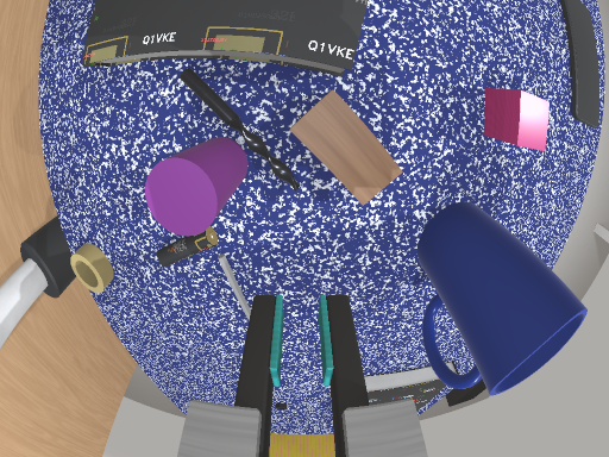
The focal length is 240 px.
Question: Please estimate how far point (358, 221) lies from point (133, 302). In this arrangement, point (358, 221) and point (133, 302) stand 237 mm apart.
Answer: 237 mm

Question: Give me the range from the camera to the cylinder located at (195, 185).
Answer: 82 mm

